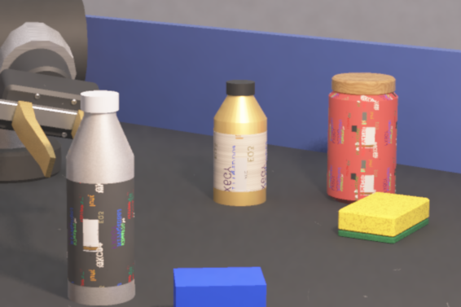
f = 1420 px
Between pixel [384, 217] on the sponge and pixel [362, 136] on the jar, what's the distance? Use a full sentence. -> As the crow flies, pixel [384, 217] on the sponge to pixel [362, 136] on the jar is 0.16 m.
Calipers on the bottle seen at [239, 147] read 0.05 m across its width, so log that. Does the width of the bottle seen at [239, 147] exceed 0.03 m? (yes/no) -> Yes.
